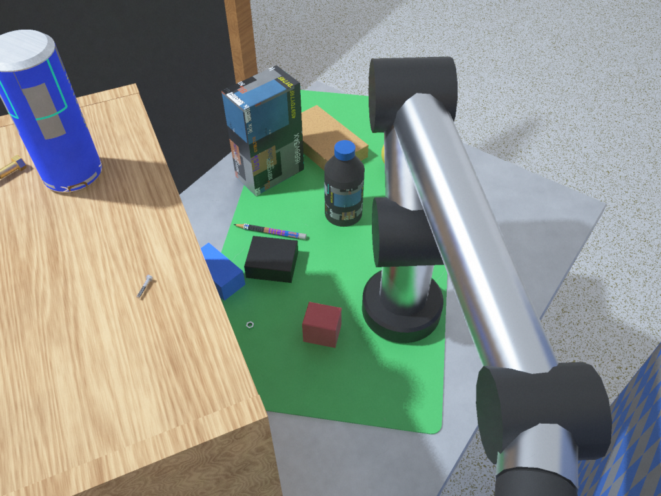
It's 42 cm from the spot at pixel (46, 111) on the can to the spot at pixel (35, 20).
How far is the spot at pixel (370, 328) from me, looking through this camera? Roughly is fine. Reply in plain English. Depth: 64 cm.
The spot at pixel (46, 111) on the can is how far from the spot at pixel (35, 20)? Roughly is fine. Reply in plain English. 42 cm
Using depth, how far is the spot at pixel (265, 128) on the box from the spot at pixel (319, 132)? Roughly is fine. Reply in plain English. I get 13 cm.
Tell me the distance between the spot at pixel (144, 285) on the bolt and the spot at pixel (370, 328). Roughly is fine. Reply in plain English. 32 cm
